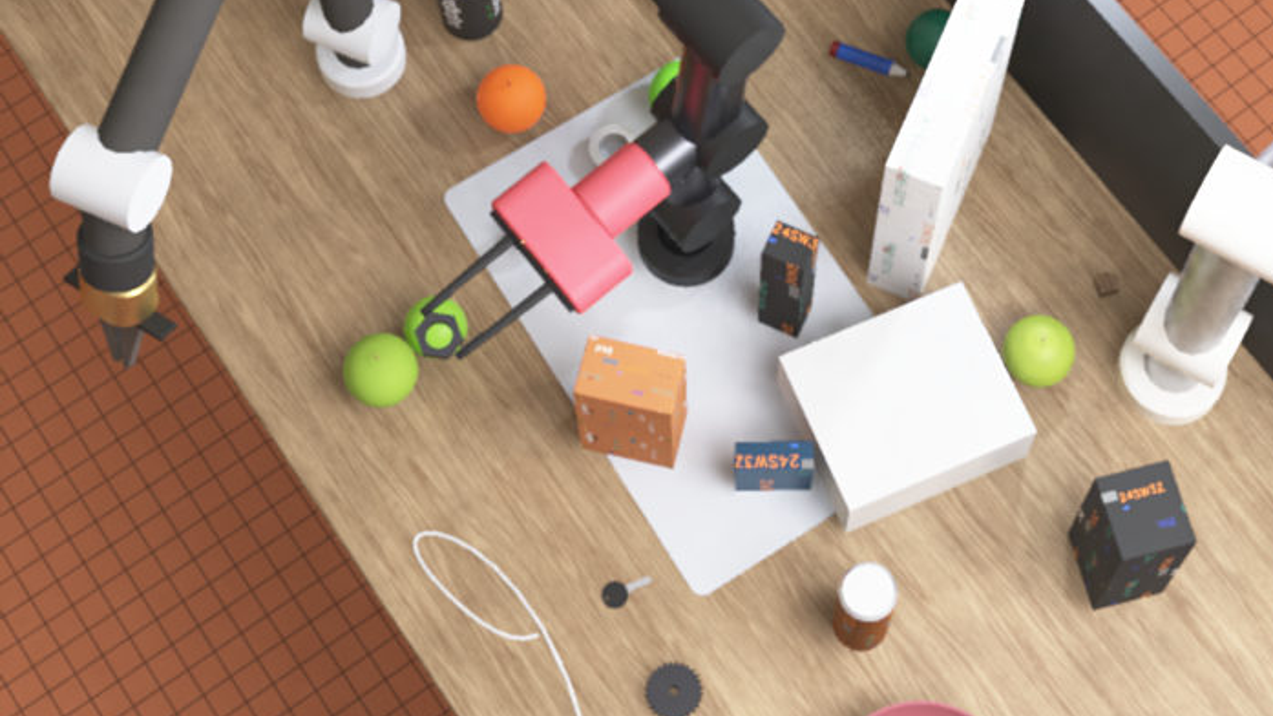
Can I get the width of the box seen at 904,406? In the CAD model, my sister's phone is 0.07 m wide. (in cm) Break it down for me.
Depth ~ 234.6 cm
Opposite edges: (813, 444), (1001, 364)
Apparent size = sqrt((1001 - 813)**2 + (444 - 364)**2) = 204 px
Focal length ~ 2470 px
Actual size = depth * apparent size / focal length = 234.6 * 204 / 2470 = 19.4 cm
